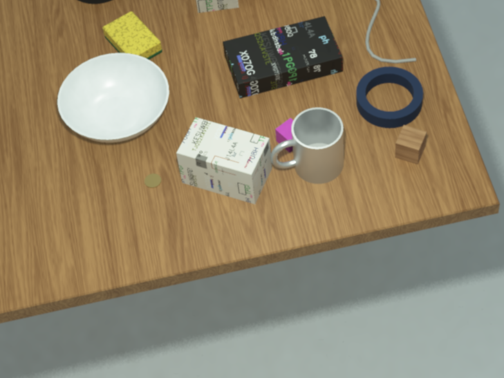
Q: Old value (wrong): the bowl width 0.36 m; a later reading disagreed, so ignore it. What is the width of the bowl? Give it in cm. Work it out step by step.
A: Distance ≈ 189.3 cm
Edges: (58, 97), (167, 97)
Size in pixels = 167 - 58 = 109 px
Focal length ≈ 1230 px
Actual size = distance * size in pixels / focal length = 189.3 * 109 / 1230 = 16.8 cm
